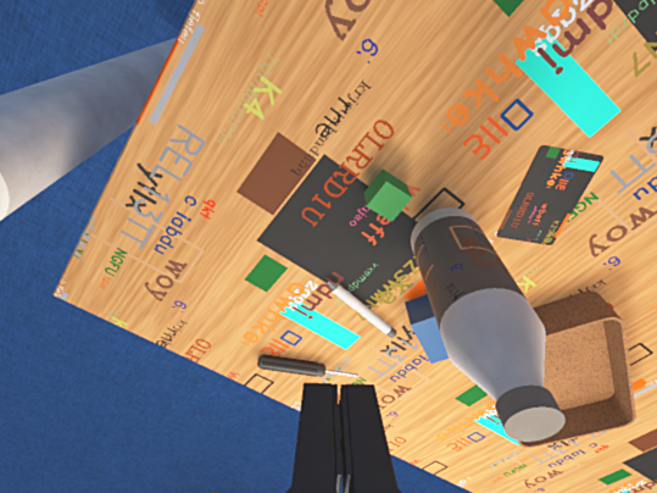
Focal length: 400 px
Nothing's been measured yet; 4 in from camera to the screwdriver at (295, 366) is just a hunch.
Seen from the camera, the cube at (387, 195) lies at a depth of 12 in.
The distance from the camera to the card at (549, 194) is 13 in.
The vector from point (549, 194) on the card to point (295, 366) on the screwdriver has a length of 12 in.
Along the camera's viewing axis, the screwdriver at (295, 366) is 17 in out.
